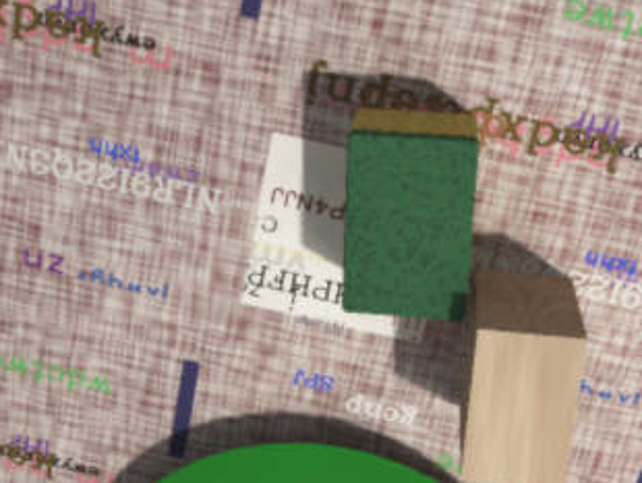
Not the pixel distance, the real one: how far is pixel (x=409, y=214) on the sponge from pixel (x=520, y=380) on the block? 0.087 m.
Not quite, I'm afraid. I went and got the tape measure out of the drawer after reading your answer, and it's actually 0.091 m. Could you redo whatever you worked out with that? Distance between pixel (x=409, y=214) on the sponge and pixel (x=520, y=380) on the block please 0.091 m.
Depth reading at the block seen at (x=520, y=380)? 0.45 m.
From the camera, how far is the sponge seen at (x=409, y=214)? 0.447 m.
